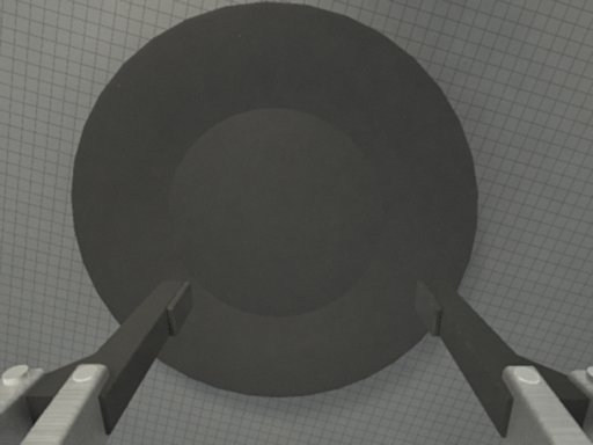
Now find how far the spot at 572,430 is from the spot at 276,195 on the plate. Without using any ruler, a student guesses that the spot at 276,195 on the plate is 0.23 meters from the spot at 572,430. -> 0.194 meters
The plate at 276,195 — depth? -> 0.238 meters
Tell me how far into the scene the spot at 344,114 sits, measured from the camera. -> 0.221 meters
